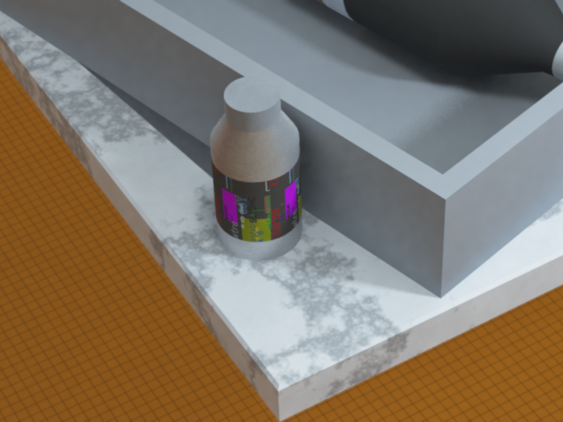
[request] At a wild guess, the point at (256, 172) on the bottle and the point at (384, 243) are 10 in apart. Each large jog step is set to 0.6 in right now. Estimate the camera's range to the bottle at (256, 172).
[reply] 35.7 in or so.
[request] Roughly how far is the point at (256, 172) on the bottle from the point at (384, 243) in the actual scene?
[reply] About 3.4 in, straight-line.
